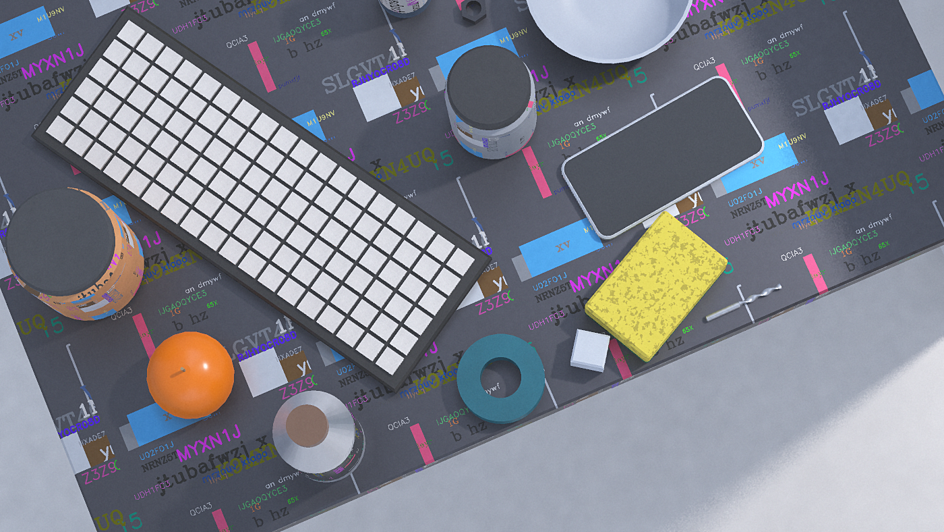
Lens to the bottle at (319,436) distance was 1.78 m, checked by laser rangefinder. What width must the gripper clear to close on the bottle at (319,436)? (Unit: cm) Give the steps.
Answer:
Distance = 178.0 cm, as given
Edge pixels: (291, 465), (347, 408)
Apparent size = √((347 - 291)² + (465 - 408)²) = 80 px
Focal length ≈ 2410 px
Actual size = distance × apparent size / focal length = 178.0 × 80 / 2410 = 5.9 cm
